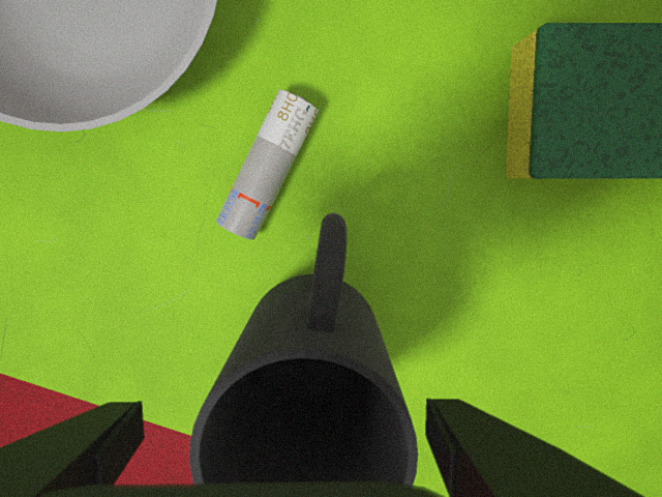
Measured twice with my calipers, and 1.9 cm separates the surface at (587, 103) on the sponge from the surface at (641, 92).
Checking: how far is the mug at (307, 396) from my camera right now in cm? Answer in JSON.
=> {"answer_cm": 20.7}
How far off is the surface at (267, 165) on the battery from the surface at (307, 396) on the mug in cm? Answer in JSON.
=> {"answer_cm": 9.9}
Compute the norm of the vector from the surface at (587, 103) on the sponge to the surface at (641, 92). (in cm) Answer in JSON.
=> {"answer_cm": 1.9}
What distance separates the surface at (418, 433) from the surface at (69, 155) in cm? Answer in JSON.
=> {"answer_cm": 18.7}
